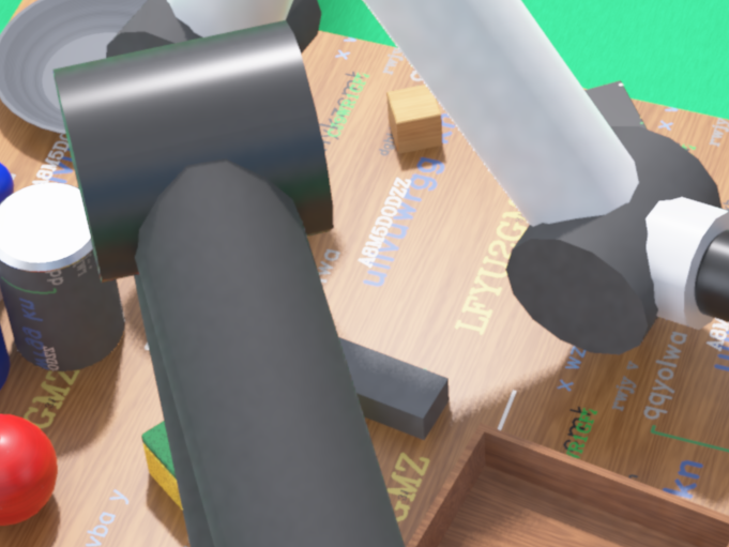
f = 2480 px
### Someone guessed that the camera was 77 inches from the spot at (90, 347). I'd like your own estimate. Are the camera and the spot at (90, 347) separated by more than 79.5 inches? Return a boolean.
False

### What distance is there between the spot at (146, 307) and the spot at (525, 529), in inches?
Approx. 18.6 inches

